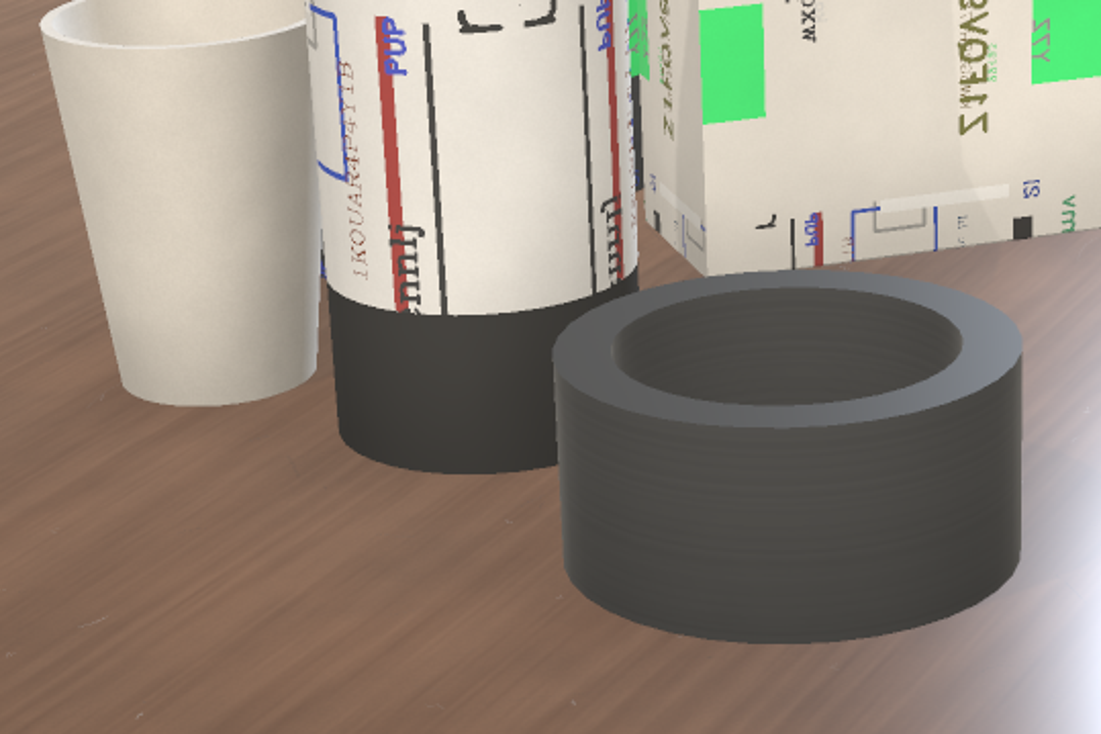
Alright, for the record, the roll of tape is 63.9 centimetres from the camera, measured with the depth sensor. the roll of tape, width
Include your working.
Distance from the camera = 63.9 cm (from the question)
Endpoints: (558, 456), (1020, 456)
Apparent size = 1020 - 558 = 462 px
Focal length ≈ 3190 px
Actual size = distance from the camera · apparent size / focal length = 63.9 · 462 / 3190 = 9.3 cm
